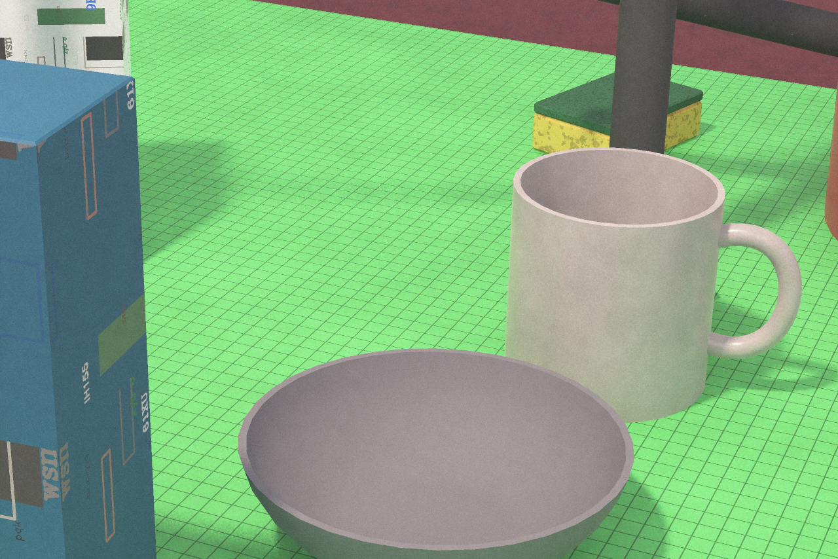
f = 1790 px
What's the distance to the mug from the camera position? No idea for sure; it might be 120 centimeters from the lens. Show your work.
Real span ≈ 12.5 cm
Edge pixels: (508, 279), (801, 294)
Span in pixels = √((801 - 508)² + (294 - 279)²) = 293 px
Depth = focal length × real span / span in pixels = 1790 × 12.5 / 293 = 76.4 cm
